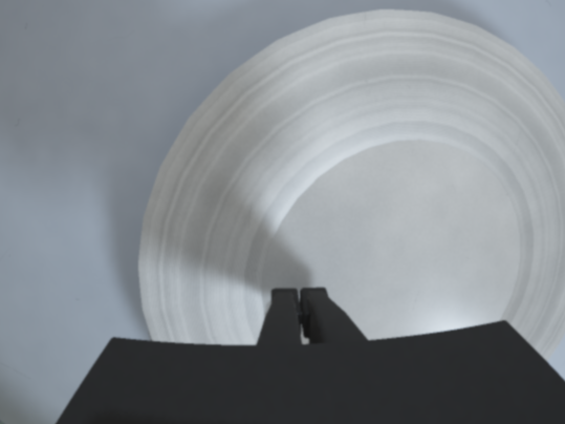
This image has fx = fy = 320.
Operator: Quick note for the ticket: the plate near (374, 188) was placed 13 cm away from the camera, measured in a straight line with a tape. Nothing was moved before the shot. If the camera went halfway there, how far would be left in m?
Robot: 0.065m
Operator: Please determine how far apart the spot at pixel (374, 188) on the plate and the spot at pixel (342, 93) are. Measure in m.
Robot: Roughly 0.041m
